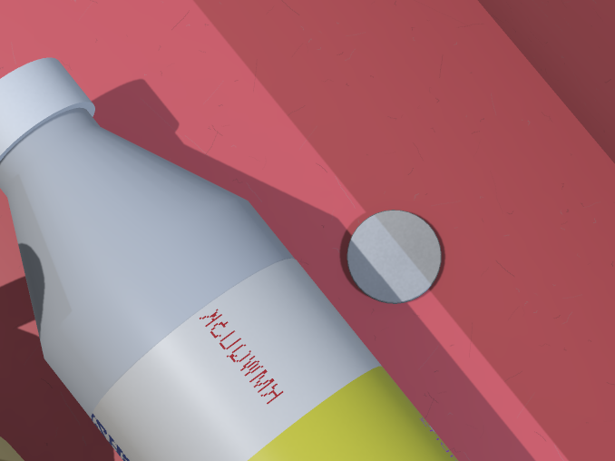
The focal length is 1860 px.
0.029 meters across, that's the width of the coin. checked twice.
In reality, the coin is 0.029 meters wide.
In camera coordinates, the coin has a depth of 0.576 meters.
